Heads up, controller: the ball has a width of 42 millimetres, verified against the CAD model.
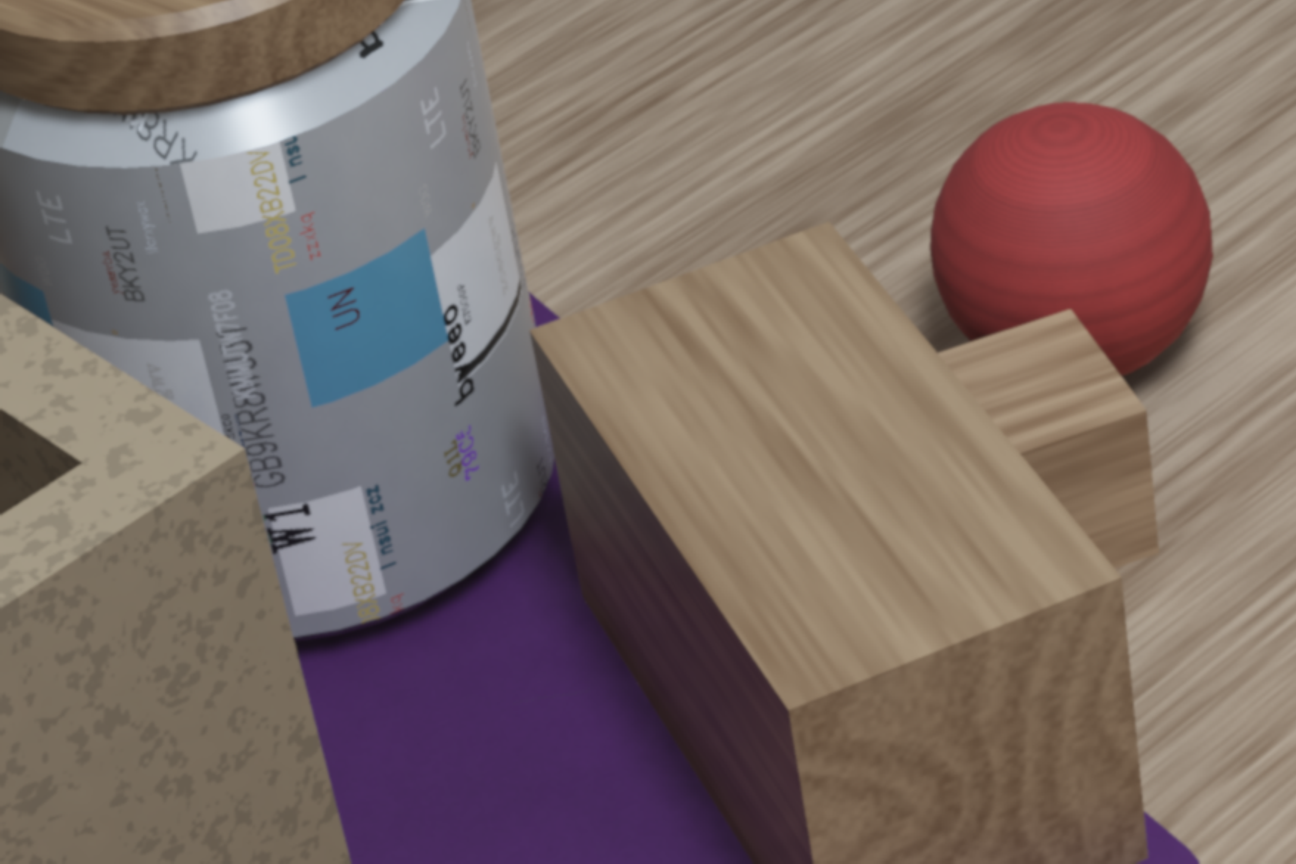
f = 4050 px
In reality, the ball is 42 millimetres wide.
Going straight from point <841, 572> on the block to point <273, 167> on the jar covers 95 millimetres.
